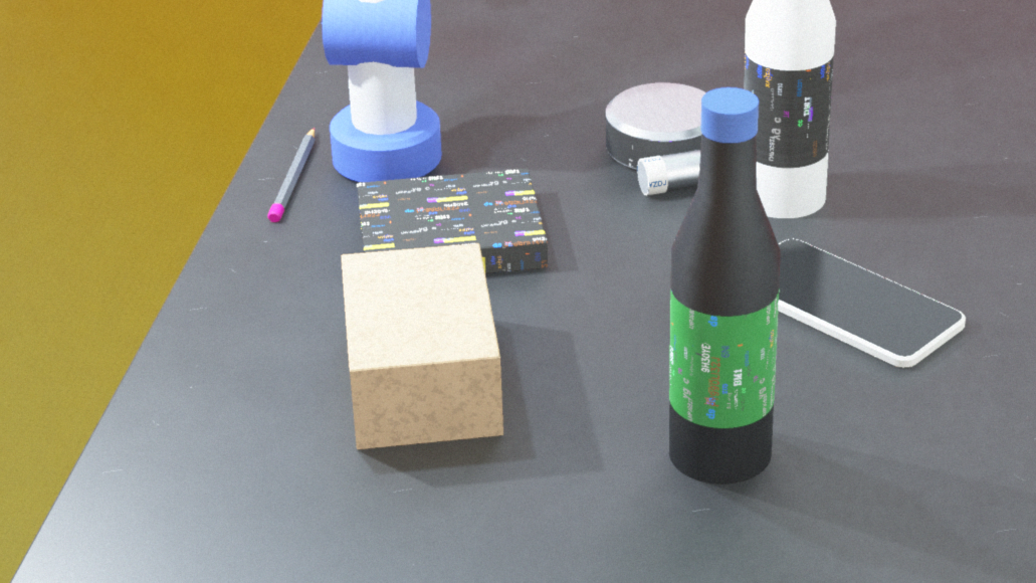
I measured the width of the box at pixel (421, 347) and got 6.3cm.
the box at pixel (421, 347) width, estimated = 6.3cm
